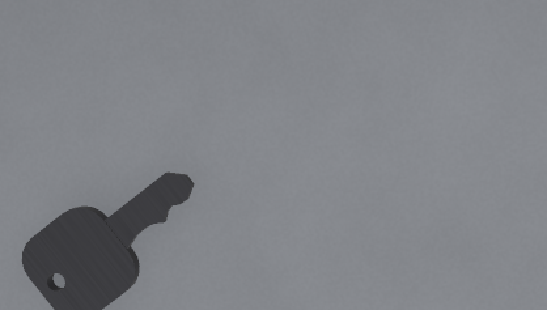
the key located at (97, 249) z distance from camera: 0.157 metres
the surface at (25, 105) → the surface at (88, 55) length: 0.017 metres
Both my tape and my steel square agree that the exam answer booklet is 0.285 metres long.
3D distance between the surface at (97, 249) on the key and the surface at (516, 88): 0.093 metres
